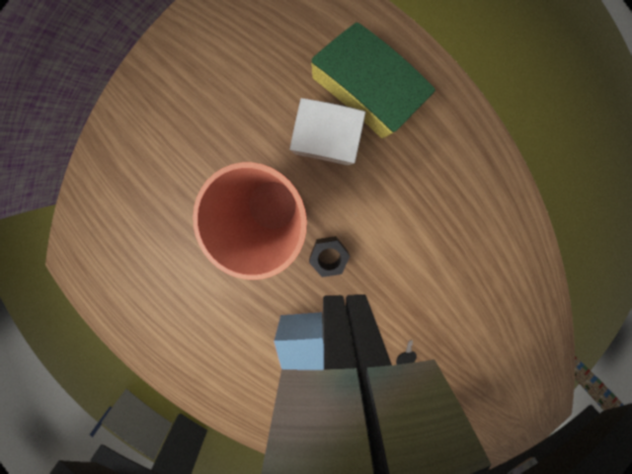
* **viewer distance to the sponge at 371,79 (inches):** 6
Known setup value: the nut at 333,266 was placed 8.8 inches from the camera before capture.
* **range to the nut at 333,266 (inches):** 8.8
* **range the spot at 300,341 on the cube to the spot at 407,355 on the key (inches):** 5.9
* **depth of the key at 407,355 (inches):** 10.2
